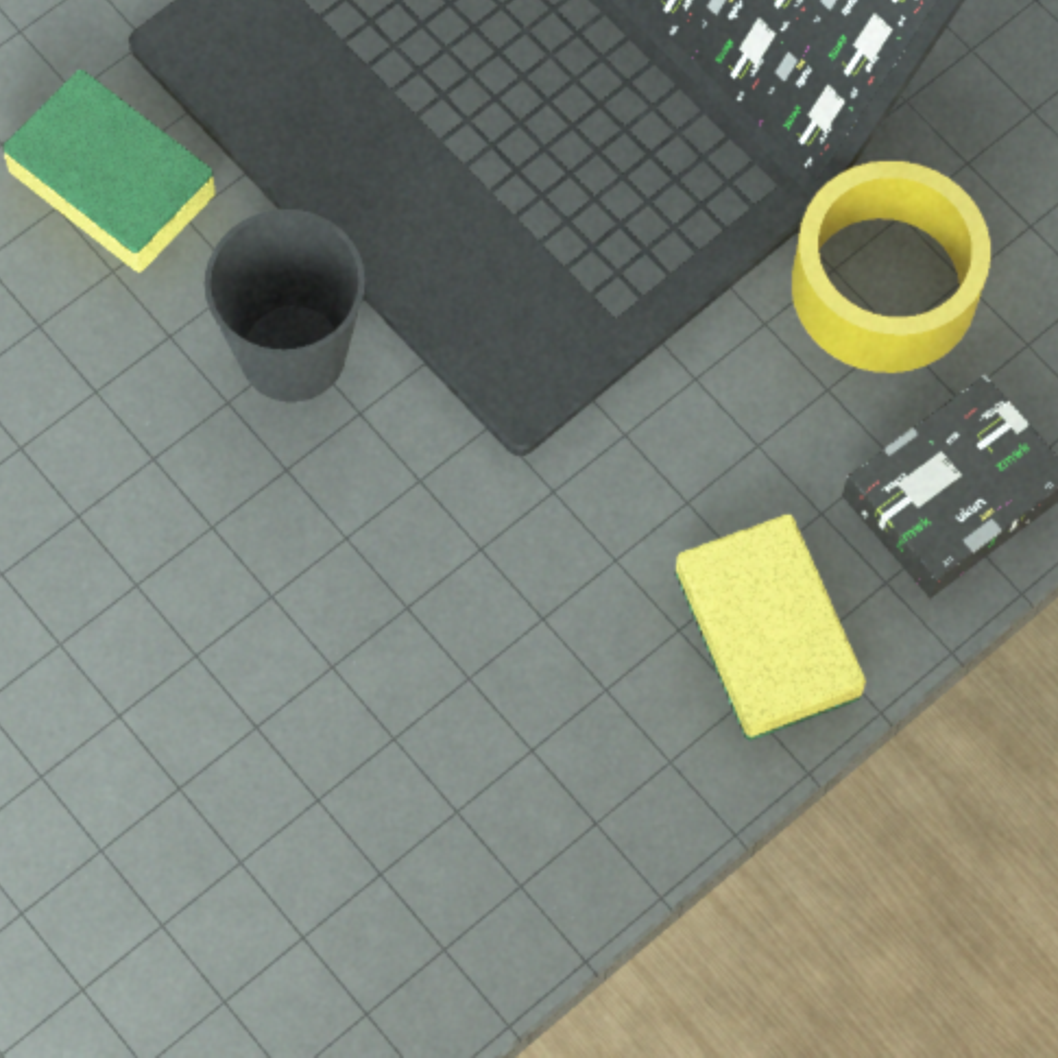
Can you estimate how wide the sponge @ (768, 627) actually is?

0.06 m

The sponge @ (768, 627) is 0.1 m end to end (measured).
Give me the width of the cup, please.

0.08 m

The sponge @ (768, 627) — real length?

0.1 m

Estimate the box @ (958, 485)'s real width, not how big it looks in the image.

0.1 m

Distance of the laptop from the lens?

1.9 m

